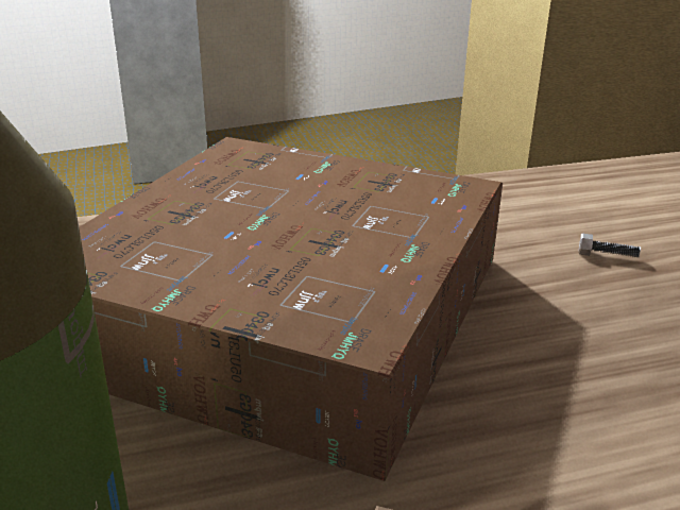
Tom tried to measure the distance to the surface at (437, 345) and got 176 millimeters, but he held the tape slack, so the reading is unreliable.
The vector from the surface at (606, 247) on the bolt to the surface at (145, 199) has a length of 222 millimeters.
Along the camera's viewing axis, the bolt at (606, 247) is 368 millimeters out.
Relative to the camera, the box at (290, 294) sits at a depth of 255 millimeters.
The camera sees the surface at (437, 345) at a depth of 273 millimeters.
